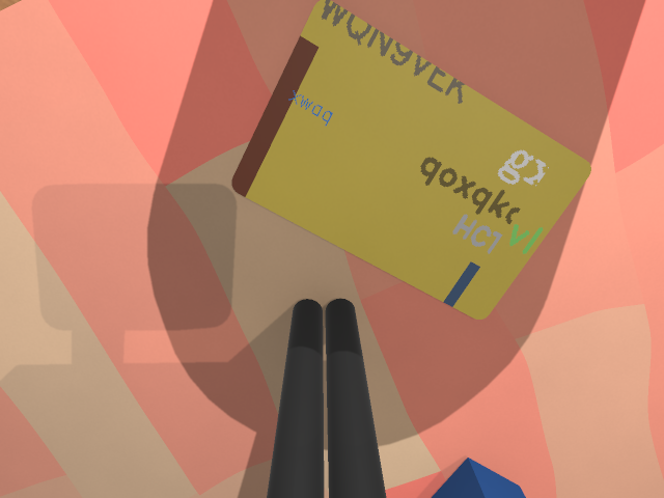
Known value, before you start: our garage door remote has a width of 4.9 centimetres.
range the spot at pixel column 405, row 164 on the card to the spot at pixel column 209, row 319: 7.4 centimetres
